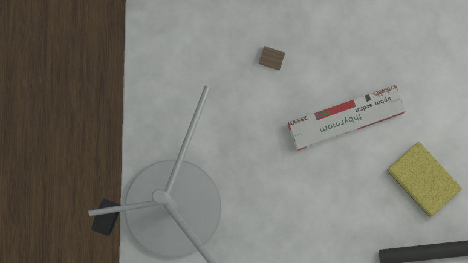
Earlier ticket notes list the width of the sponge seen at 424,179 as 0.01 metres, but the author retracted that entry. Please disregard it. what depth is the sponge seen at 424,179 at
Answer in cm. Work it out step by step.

Real span ≈ 7.0 cm
Opposite edges: (408, 193), (440, 164)
Span in the image = √((440 - 408)² + (193 - 164)²) = 43 px
Focal length ≈ 1290 px
Depth = focal length × real span / span in the image = 1290 × 7.0 / 43 = 210.0 cm
